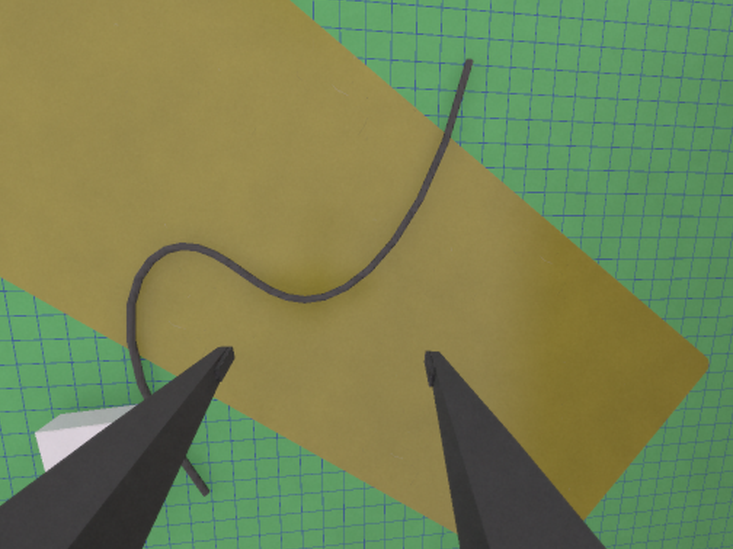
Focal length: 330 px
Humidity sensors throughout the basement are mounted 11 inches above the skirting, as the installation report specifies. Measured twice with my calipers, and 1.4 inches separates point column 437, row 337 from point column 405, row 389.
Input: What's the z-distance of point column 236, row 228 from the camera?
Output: Depth: 6.5 inches.
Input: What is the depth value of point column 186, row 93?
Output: The camera is 6 inches from point column 186, row 93.
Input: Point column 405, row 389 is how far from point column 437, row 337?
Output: From what you told me, 1.4 inches.
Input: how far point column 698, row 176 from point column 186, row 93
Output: Straight line: 11 inches.
